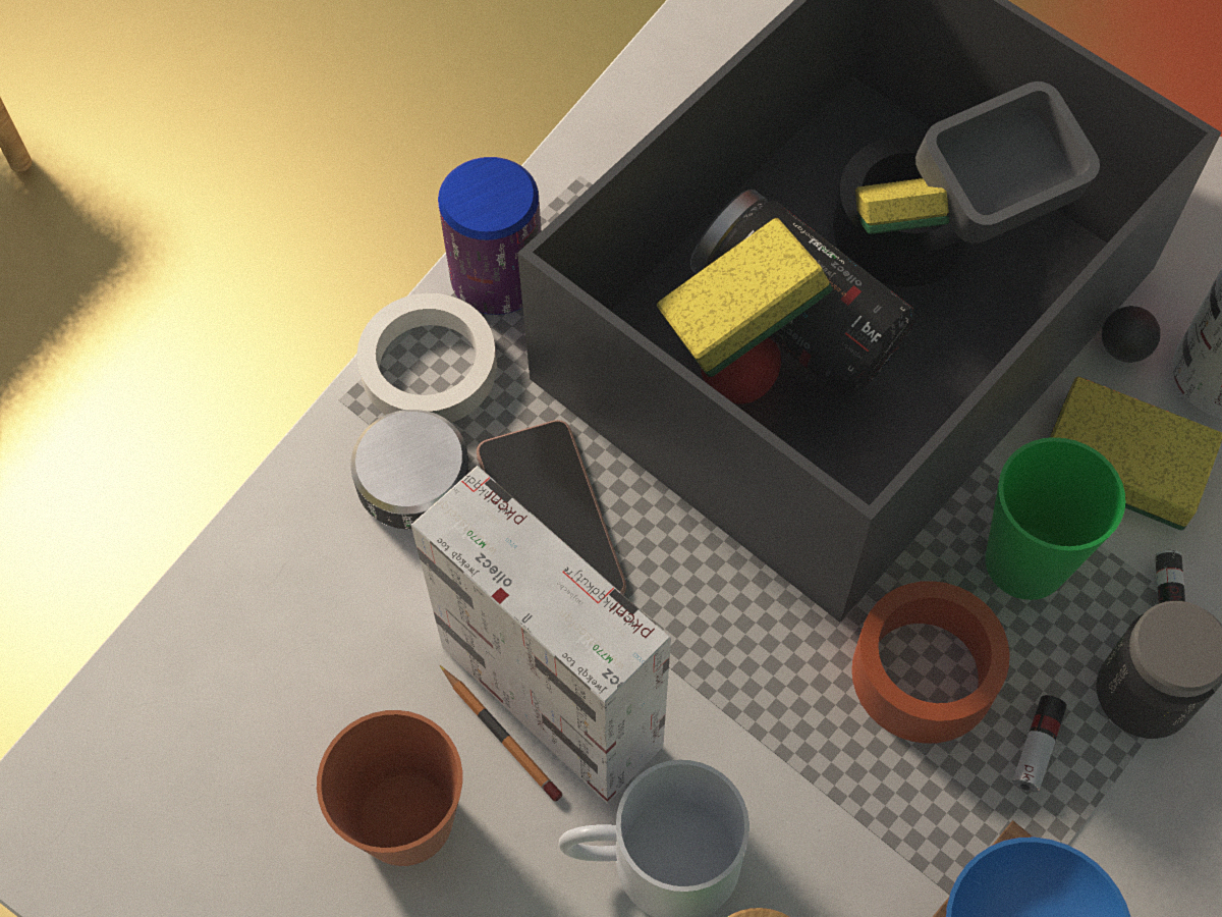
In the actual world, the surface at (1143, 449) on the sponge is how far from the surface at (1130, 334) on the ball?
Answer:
0.09 m
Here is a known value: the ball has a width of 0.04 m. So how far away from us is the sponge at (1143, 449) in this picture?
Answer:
1.2 m
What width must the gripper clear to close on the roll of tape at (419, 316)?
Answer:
0.1 m
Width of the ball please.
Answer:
0.04 m
